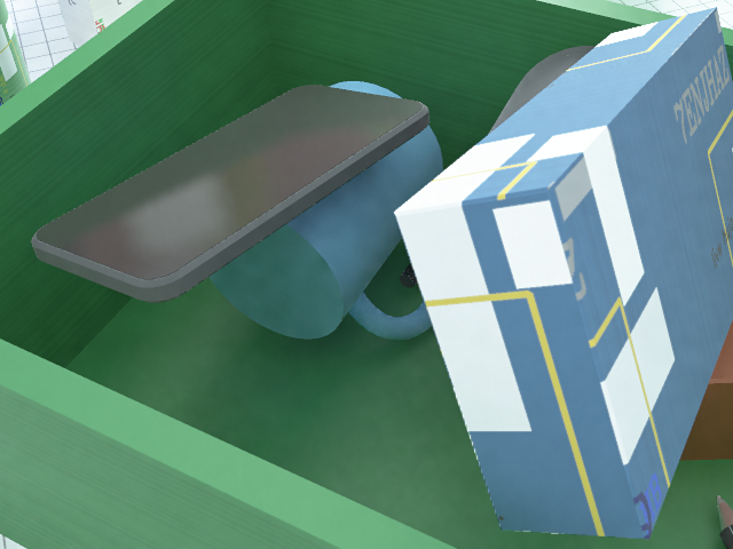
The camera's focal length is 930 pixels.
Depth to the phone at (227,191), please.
12.4 inches

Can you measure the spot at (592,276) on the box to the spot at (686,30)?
5.4 inches

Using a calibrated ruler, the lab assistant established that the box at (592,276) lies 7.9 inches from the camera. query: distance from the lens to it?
7.9 inches

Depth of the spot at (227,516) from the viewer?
9.1 inches

